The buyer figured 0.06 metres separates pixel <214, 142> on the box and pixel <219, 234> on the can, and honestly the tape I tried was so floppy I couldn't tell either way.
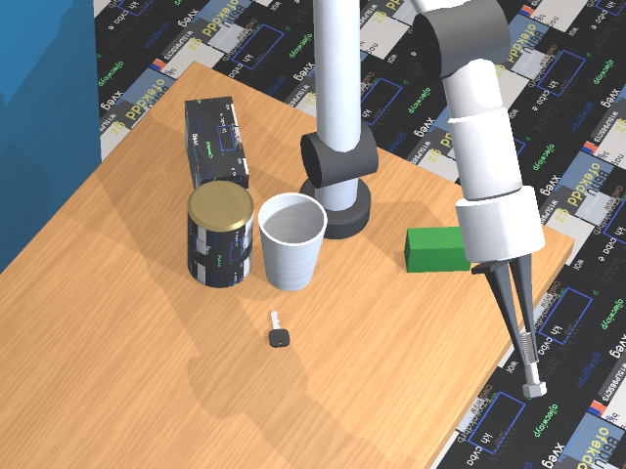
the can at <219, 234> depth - 2.1 metres
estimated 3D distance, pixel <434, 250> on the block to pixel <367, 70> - 1.12 metres
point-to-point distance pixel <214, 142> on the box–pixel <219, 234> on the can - 0.16 metres
